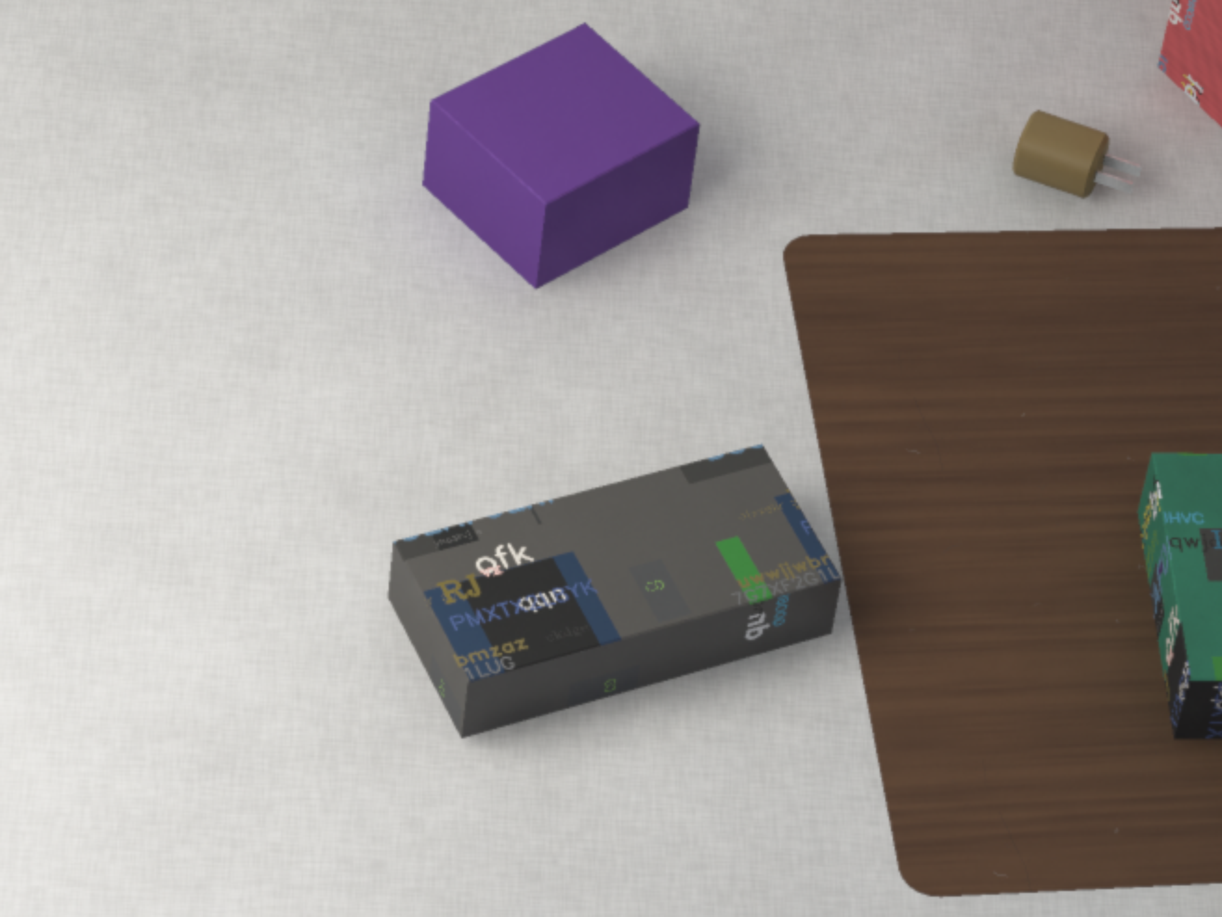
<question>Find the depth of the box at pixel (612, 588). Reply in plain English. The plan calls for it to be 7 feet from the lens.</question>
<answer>About 7.4 feet from the camera.</answer>
